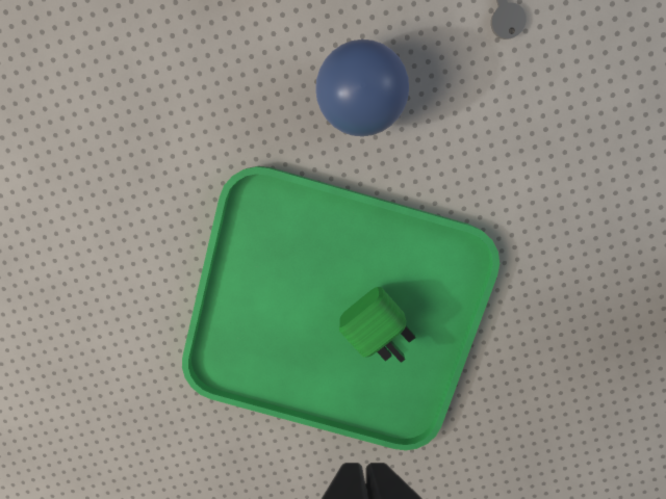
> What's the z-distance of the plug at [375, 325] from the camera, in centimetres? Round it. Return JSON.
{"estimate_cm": 34}
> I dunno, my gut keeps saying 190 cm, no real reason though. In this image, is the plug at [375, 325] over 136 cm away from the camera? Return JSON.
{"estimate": false}
